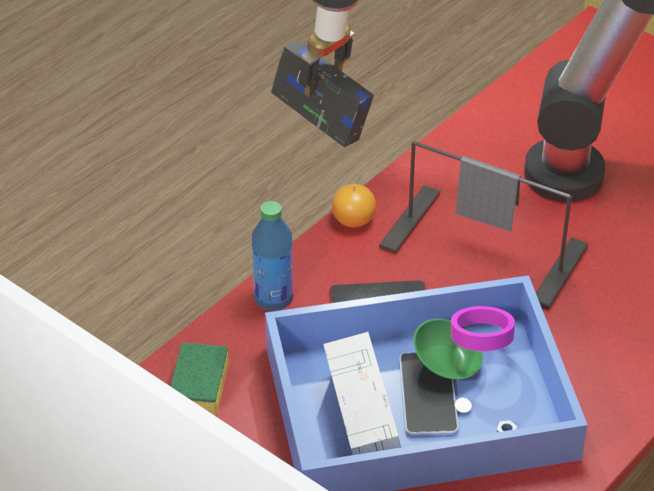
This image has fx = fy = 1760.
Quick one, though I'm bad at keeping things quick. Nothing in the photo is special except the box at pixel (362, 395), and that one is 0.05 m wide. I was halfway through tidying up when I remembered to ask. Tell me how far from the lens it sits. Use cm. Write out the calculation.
Physical size = 5.0 cm (given)
Edges: (339, 401), (384, 389)
Apparent size = √((384 - 339)² + (401 - 389)²) = 47 px
Depth = focal length · physical size / apparent size = 1760 · 5.0 / 47 = 187.2 cm
